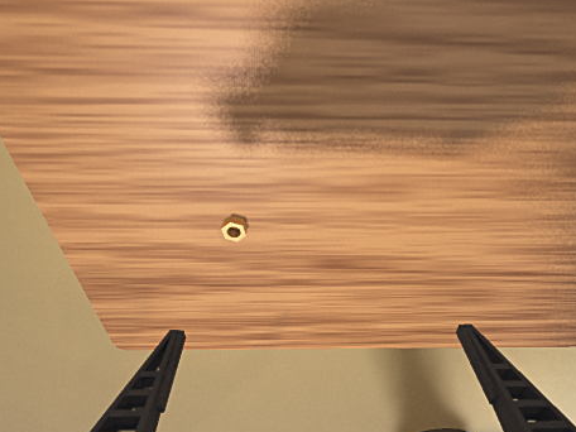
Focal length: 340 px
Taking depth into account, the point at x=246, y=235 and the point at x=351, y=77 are 10.7 centimetres apart.
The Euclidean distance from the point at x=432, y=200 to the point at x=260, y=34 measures 12.5 centimetres.
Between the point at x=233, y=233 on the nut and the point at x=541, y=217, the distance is 18.6 centimetres.
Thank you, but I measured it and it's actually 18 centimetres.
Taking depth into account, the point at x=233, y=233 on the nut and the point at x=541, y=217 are 18 centimetres apart.
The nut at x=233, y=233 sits 20 centimetres from the camera.
